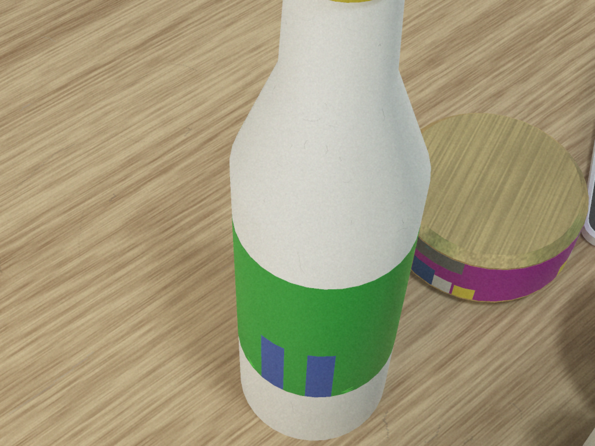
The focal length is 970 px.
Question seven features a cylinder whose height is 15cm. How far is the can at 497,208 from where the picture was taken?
Around 40.8cm

